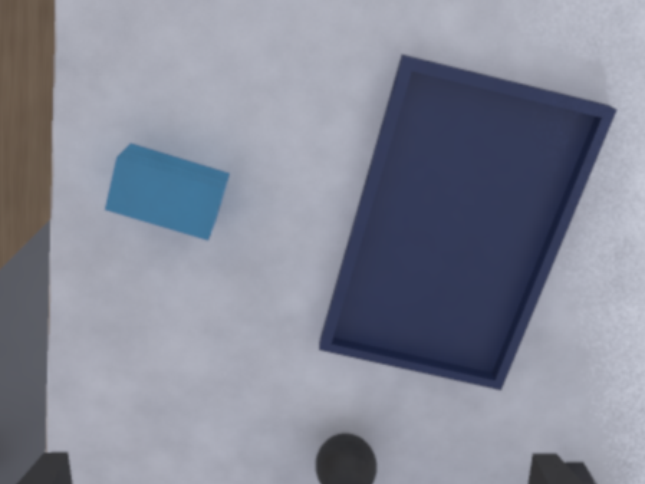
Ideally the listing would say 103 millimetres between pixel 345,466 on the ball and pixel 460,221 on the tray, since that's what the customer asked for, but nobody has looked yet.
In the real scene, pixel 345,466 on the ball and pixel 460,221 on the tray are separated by 179 millimetres, point to point.
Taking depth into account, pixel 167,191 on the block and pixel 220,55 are 85 millimetres apart.
